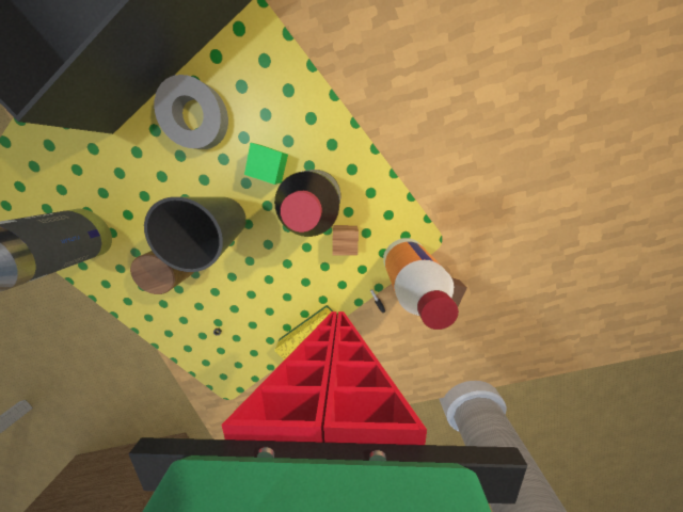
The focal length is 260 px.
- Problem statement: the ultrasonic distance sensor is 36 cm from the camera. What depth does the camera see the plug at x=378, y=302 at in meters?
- Roughly 0.346m from the viewpoint.
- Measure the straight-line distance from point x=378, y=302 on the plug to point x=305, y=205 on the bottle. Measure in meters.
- Around 0.198m.
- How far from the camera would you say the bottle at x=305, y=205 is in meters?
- Somewhere near 0.193m.
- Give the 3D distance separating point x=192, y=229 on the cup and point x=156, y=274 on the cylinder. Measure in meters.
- approx 0.066m
